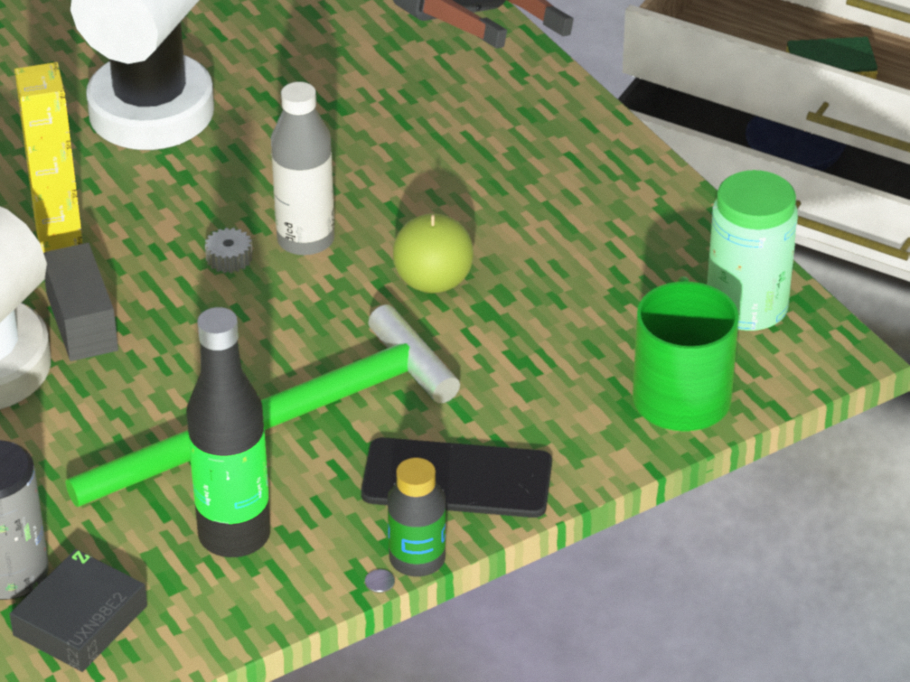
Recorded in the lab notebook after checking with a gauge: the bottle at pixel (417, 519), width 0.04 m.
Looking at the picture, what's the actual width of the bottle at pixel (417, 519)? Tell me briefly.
The span of the bottle at pixel (417, 519) from edge to edge is 0.04 m.

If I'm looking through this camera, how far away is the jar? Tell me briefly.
The camera is separated from the jar by 2.1 m.

